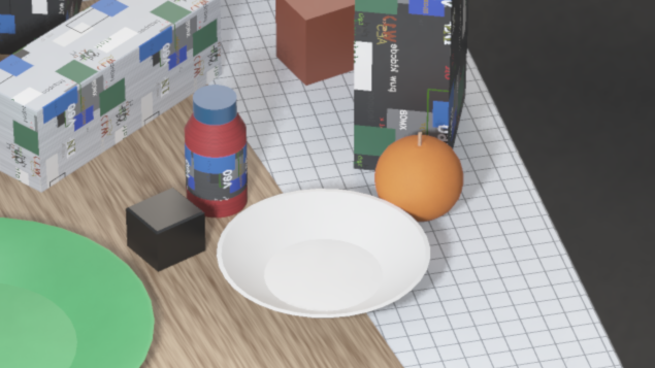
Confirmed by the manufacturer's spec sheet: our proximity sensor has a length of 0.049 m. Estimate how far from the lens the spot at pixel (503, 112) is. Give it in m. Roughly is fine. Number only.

4.2

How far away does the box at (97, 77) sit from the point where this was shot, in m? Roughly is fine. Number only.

2.5

